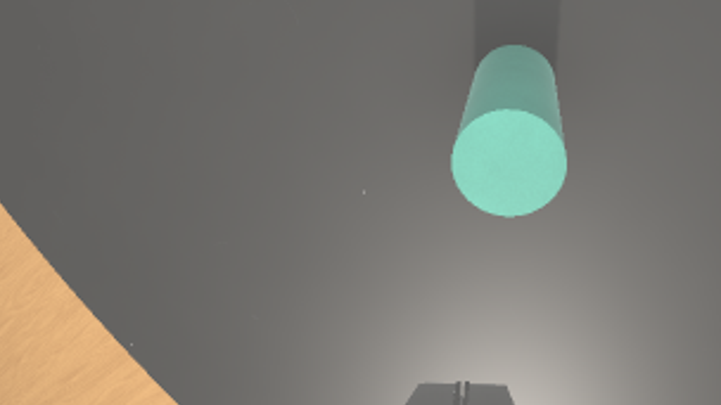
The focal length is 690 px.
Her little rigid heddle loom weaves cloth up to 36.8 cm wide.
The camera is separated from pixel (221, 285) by 33.4 cm.
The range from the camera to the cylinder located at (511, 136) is 18.2 cm.
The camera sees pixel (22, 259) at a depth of 157.6 cm.
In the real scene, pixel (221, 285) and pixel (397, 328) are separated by 8.8 cm, point to point.
